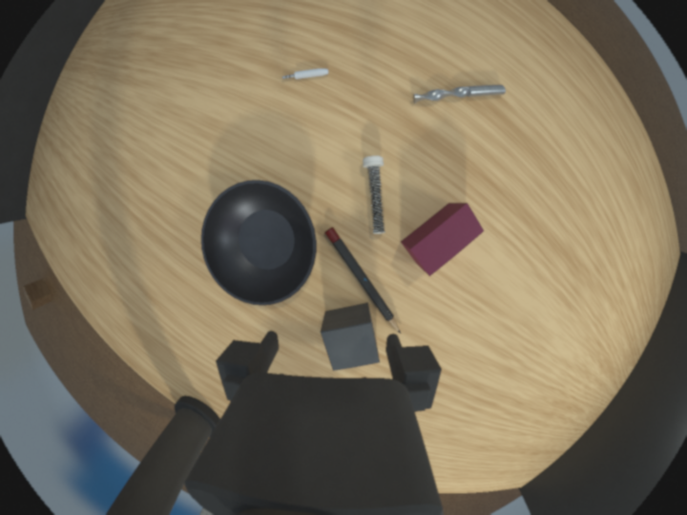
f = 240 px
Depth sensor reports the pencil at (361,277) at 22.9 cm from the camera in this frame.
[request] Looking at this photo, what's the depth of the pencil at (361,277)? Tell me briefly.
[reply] It's 22.9 cm.
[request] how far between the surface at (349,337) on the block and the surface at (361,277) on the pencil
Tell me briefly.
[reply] Straight line: 5.8 cm.
